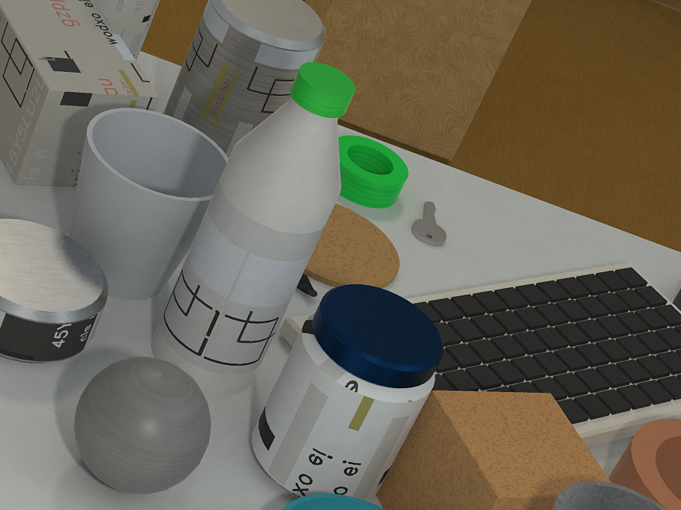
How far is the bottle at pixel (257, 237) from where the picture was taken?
1.059 meters
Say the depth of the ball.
0.986 meters
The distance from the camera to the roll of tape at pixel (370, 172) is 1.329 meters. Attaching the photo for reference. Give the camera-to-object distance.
1.329 meters
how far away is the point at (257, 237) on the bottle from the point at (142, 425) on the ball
0.128 meters
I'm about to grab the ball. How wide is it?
0.065 meters
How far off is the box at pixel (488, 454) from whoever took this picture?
1.026 meters
